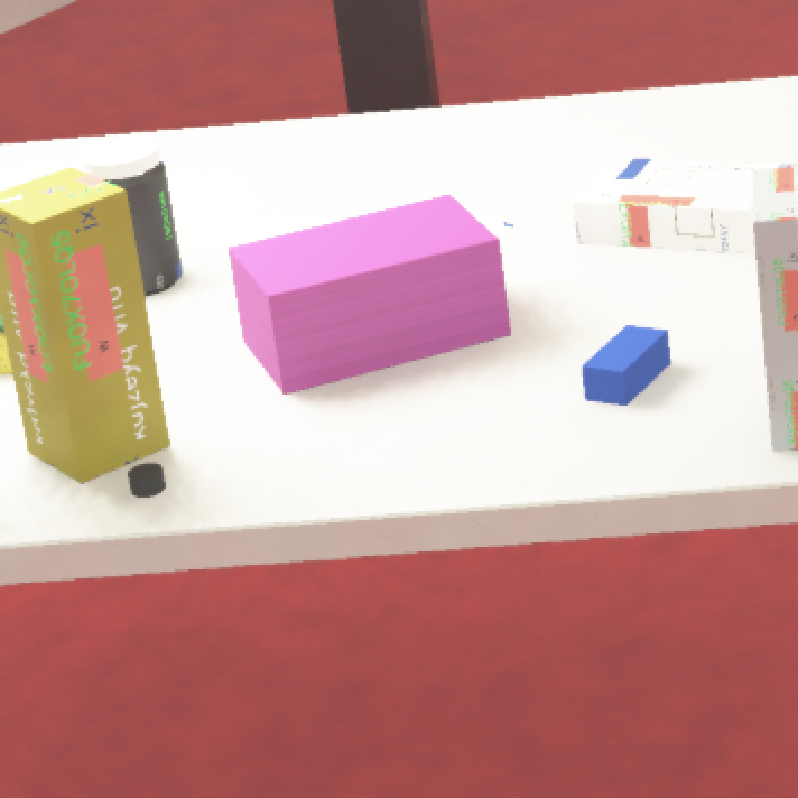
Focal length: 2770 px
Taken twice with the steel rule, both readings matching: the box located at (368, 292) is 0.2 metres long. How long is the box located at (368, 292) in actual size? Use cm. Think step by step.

True size = 20.0 cm (as stated)
Answer: 20.0 cm
